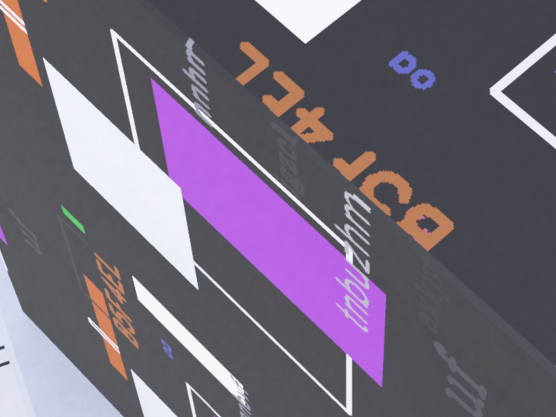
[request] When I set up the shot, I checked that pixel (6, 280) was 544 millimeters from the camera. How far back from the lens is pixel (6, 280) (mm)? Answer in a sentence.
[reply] The depth is 544 millimeters.
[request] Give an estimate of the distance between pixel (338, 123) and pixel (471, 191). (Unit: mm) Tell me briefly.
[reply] 23 millimeters
